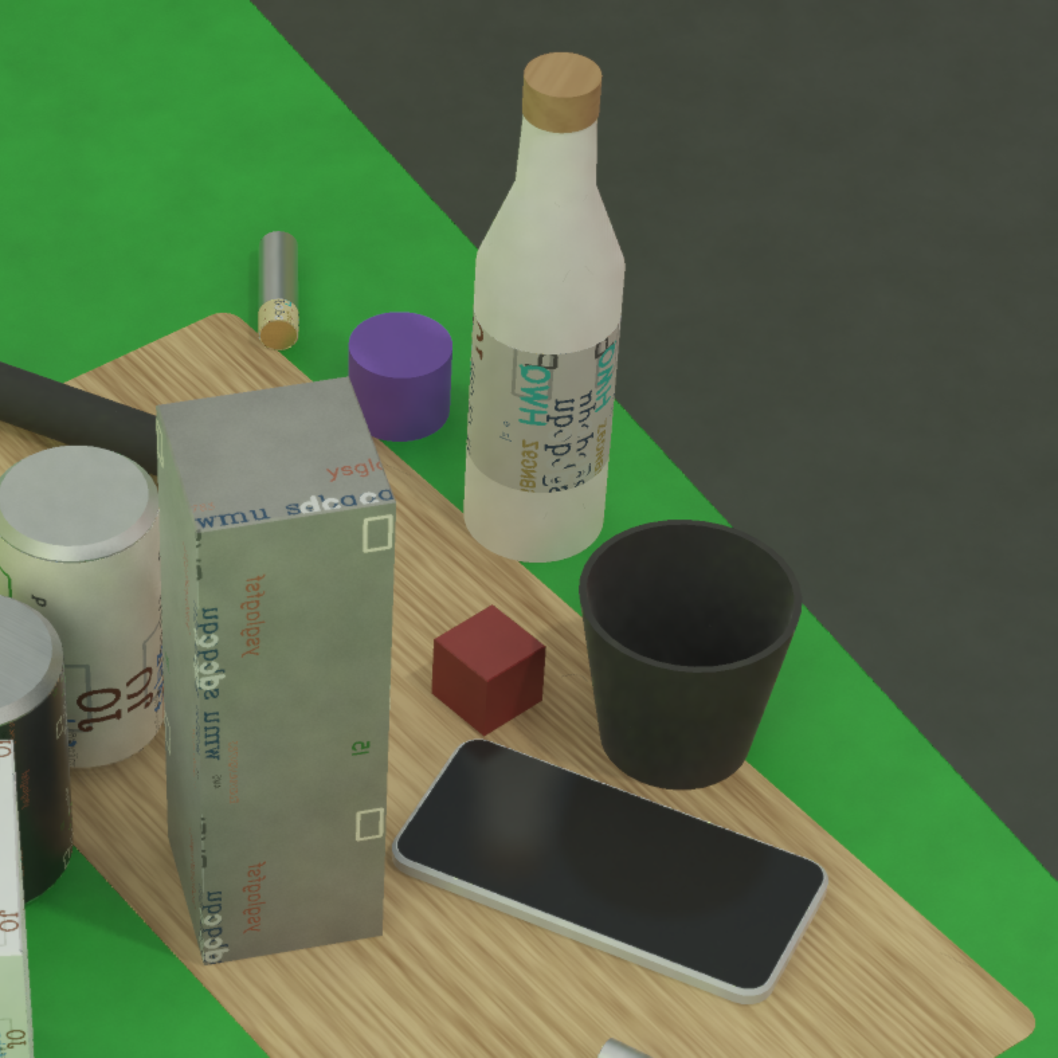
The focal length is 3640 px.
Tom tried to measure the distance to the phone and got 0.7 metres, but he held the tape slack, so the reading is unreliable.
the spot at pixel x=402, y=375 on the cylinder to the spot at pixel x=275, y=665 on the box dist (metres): 0.3
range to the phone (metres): 1.4
